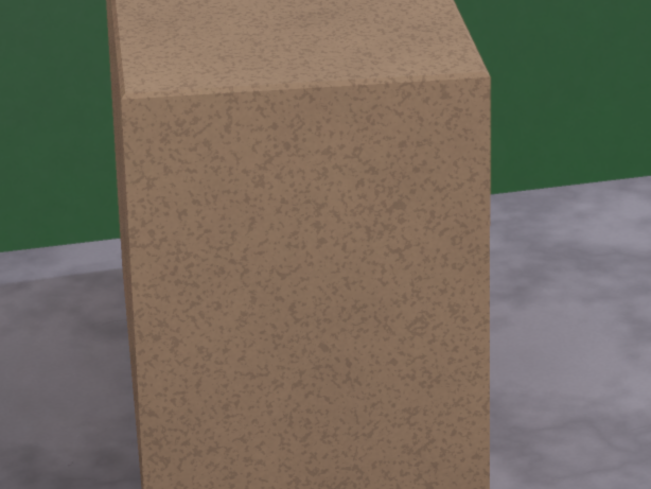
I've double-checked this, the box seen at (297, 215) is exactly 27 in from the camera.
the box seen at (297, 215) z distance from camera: 27 in
